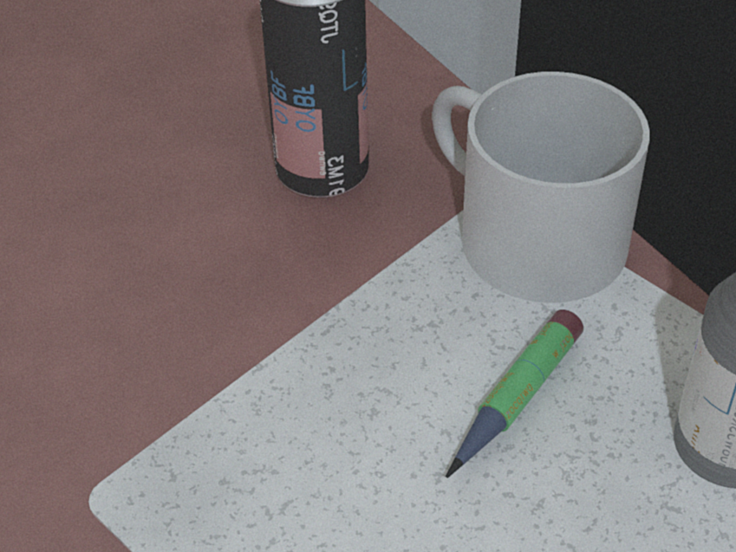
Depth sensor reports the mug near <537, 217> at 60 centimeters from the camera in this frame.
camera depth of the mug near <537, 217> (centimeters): 60
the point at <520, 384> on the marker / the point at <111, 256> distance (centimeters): 23
